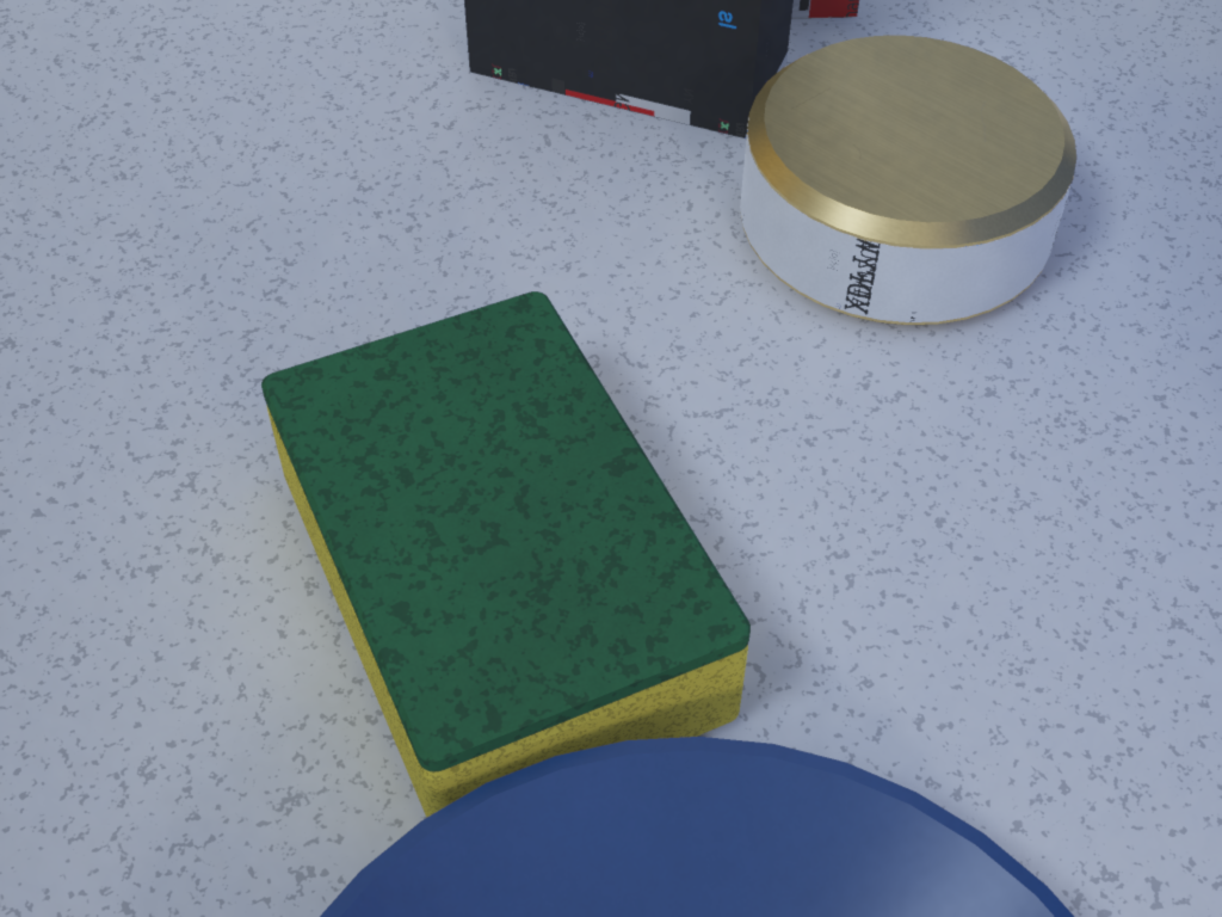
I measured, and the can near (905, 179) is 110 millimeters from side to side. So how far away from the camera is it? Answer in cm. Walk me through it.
Real span ~ 11.0 cm (from the question)
Endpoints: (744, 162), (1066, 198)
Span in pixels = sqrt((1066 - 744)**2 + (198 - 162)**2) = 324 px
Focal length ~ 1520 px
Distance = focal length * real span / span in pixels = 1520 * 11.0 / 324 = 51.6 cm
